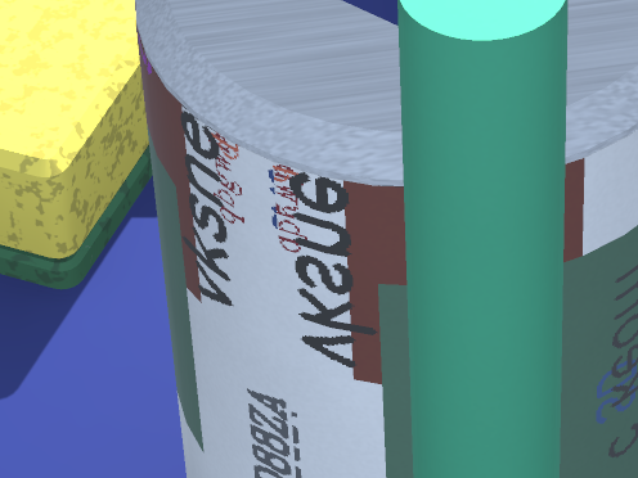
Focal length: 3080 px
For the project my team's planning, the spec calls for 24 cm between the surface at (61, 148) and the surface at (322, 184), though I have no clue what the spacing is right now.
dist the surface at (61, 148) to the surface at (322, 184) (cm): 13
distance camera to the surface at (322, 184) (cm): 37
